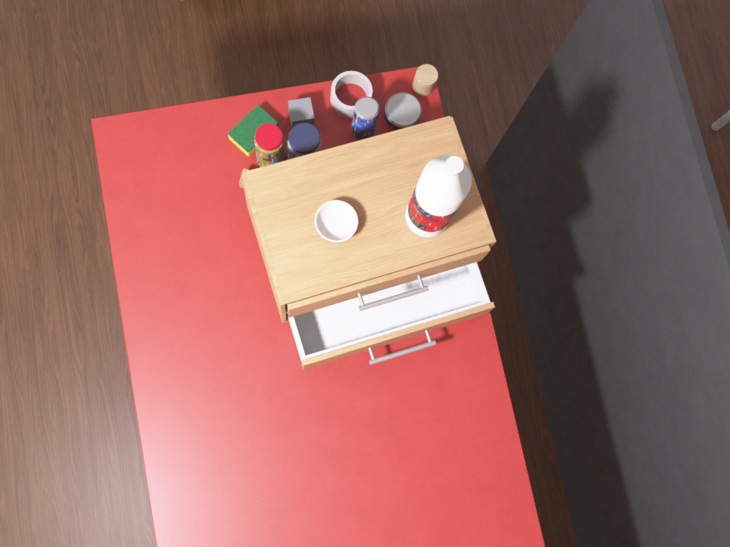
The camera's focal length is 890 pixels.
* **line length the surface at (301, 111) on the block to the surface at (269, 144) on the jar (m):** 0.17
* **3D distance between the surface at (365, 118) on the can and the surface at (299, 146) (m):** 0.15
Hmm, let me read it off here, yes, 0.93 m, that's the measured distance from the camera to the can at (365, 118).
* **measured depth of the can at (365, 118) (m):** 0.93
